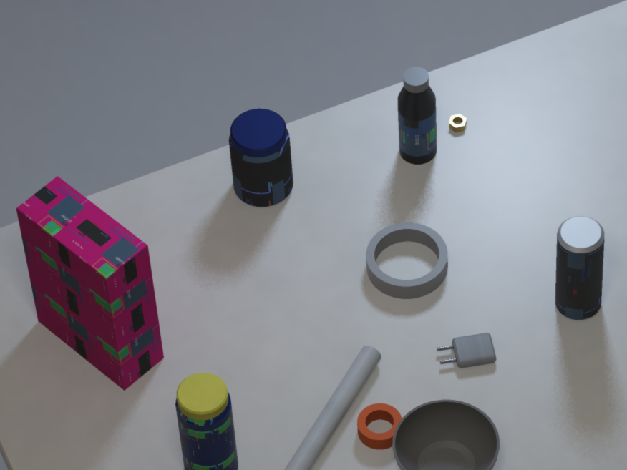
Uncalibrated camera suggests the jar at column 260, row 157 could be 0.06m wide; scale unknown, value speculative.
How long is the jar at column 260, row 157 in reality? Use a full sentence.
The overall length of the jar at column 260, row 157 works out to 0.12m.
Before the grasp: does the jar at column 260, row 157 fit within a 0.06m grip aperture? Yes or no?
no
